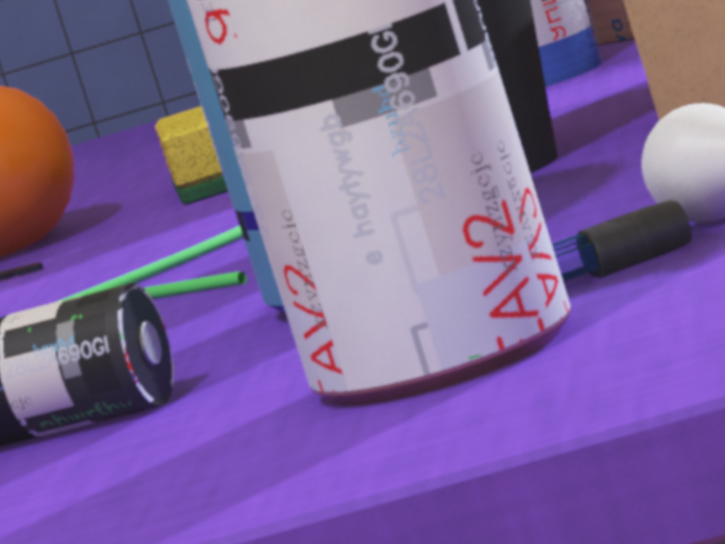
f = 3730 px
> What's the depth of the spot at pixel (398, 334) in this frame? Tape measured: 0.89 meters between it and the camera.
0.89 meters
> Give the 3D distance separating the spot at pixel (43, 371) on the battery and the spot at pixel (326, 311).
roughly 0.111 meters
